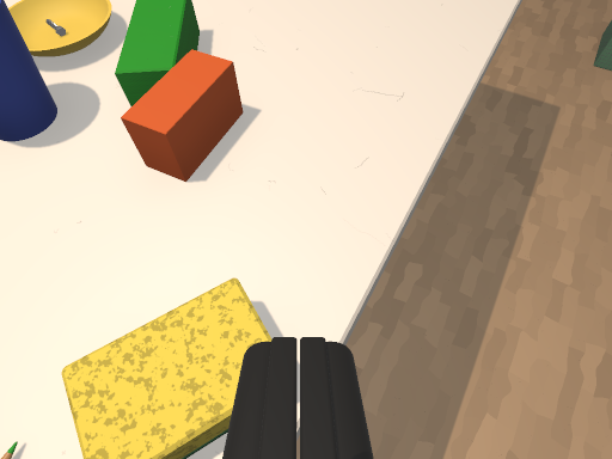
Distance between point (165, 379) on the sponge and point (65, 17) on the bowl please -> 0.4 meters.
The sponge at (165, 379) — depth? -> 0.19 meters.
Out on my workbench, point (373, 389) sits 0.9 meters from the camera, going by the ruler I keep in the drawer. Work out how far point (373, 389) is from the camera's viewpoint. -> 0.9 meters.
